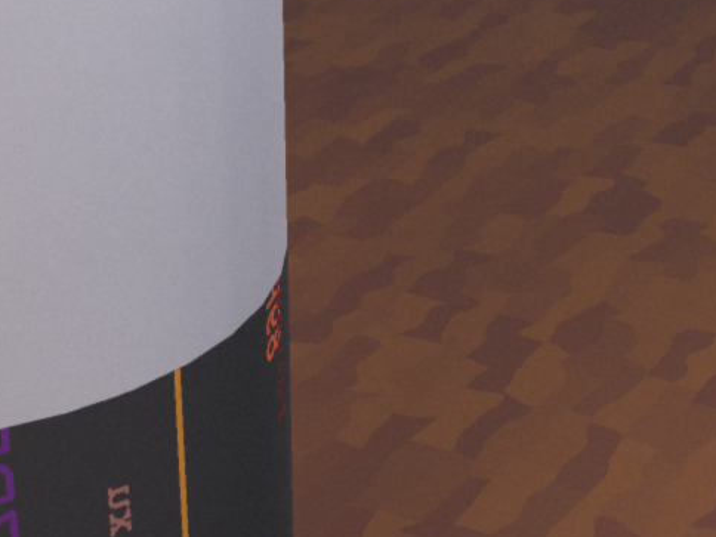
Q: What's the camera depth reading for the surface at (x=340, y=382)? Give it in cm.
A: 51.4cm
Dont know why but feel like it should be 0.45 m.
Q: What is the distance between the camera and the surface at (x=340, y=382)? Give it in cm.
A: 51.4cm
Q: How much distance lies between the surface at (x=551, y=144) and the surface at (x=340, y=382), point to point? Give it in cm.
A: 17.1cm
